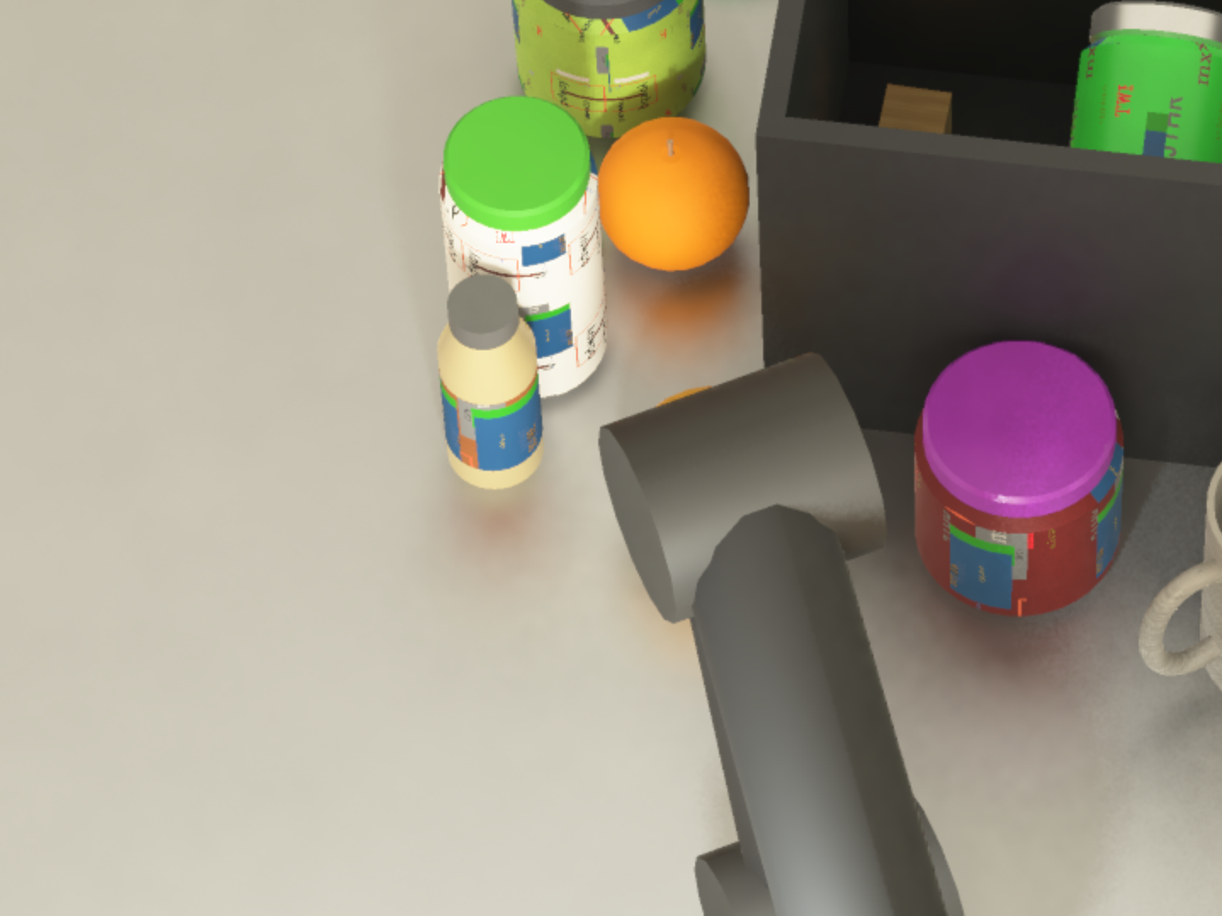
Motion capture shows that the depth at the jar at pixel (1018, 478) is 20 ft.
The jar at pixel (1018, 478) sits 20 ft from the camera.
